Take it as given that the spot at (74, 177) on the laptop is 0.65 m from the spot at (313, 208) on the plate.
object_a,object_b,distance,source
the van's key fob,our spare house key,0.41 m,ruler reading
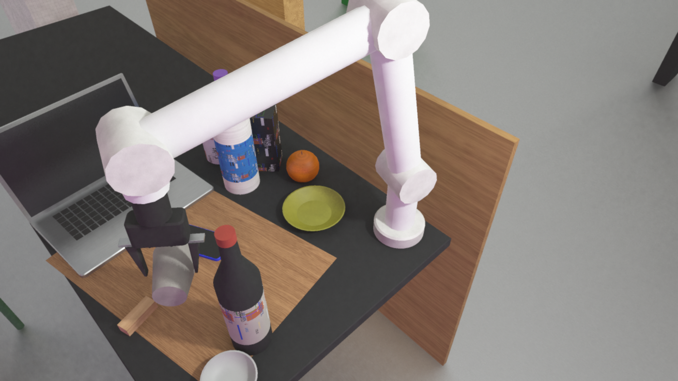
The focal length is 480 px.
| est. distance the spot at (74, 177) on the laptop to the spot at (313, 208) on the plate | 0.65 m. |
